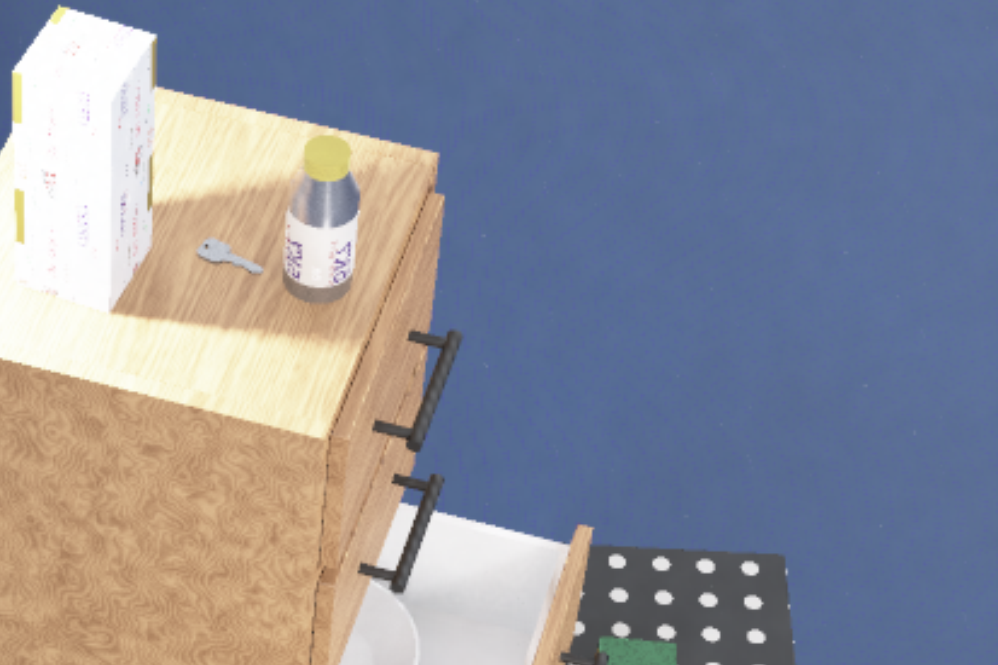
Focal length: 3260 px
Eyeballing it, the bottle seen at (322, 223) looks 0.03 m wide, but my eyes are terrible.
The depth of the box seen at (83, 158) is 2.03 m.
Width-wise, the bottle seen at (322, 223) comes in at 0.04 m.
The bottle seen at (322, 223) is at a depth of 2.08 m.
